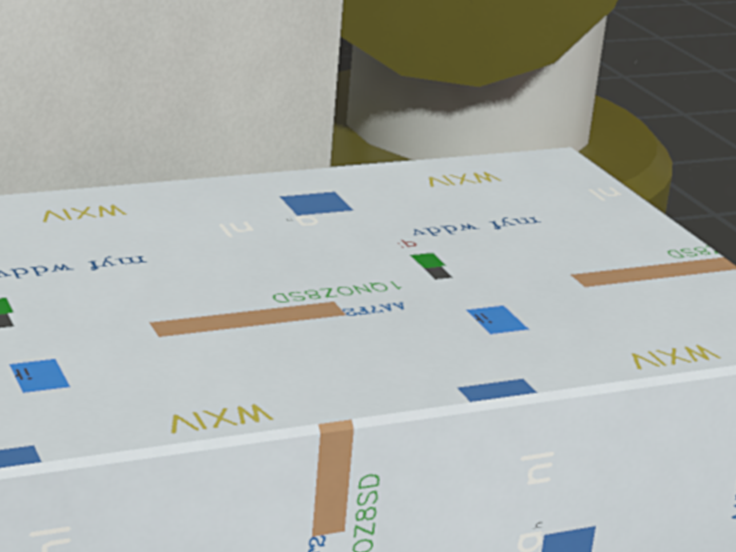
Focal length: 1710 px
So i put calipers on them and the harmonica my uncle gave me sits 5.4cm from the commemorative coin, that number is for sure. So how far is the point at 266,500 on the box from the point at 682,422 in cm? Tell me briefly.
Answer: Close to 5.4cm.
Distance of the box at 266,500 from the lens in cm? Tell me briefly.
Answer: Approximately 18.9cm.
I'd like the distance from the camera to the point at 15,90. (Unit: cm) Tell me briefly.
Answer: Approximately 25.7cm.
